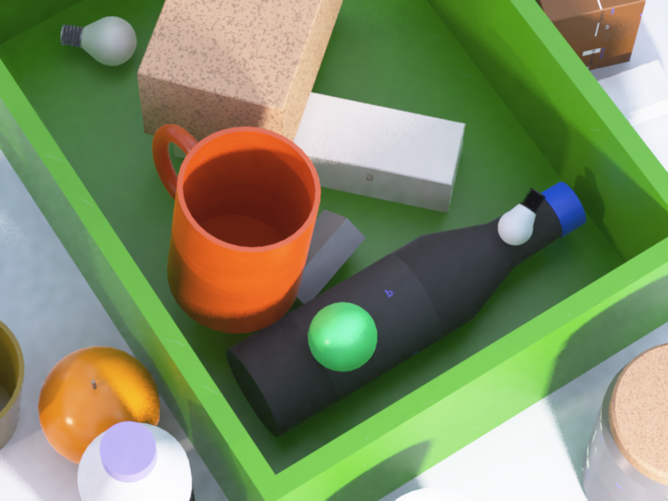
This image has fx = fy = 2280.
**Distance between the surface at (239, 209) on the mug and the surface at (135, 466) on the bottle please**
0.22 m

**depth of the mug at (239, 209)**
1.37 m

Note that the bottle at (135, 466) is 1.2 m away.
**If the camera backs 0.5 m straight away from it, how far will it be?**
1.7 m

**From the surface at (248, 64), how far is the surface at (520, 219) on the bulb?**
0.19 m

